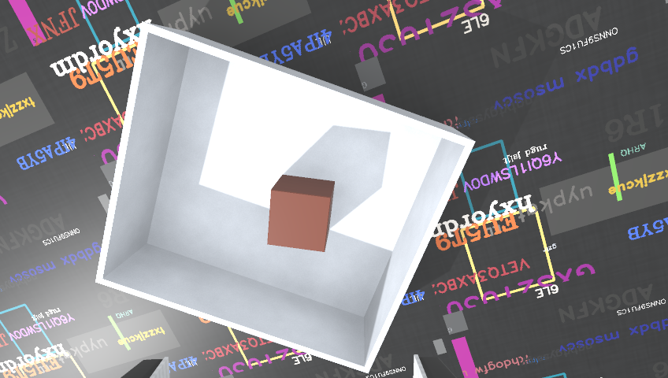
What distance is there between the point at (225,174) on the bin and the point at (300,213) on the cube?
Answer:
Roughly 2.9 inches
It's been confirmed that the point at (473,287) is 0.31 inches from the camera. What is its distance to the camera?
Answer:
Roughly 11.9 inches. The 0.31 inches figure must have the wrong number or unit.
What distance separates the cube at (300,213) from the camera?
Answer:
Roughly 9.8 inches
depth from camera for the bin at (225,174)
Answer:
Roughly 11.3 inches
